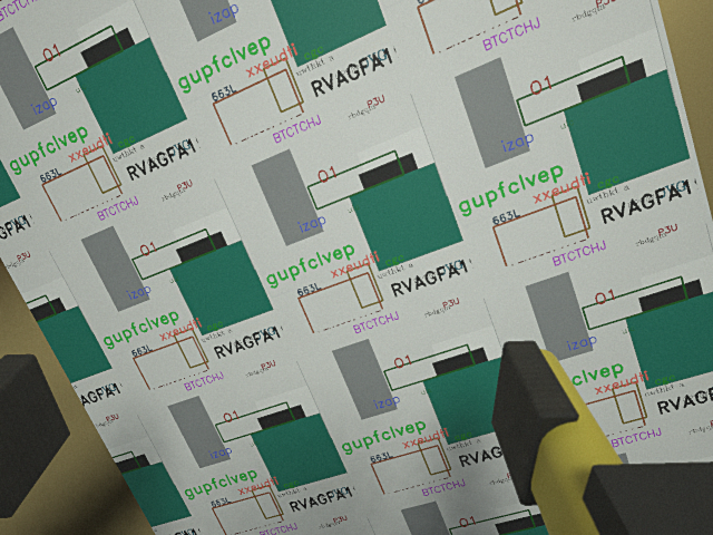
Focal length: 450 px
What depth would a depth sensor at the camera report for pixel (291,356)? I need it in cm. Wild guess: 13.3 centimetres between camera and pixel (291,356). 14.8 cm
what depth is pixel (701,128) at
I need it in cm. 11.9 cm
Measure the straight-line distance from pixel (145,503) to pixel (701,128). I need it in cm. 21.8 cm
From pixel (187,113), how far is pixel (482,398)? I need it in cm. 12.7 cm
